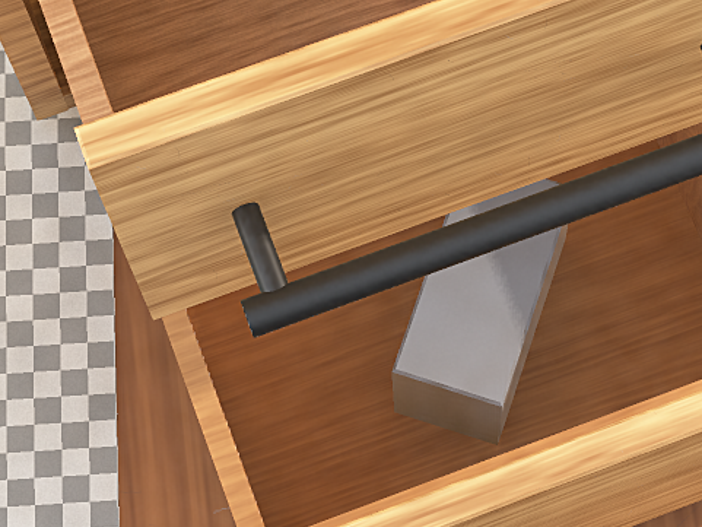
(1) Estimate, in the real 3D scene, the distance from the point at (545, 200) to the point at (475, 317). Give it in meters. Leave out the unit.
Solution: 0.158
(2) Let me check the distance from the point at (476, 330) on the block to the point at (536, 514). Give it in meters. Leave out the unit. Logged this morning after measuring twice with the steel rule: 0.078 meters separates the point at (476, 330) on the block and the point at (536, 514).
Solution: 0.078
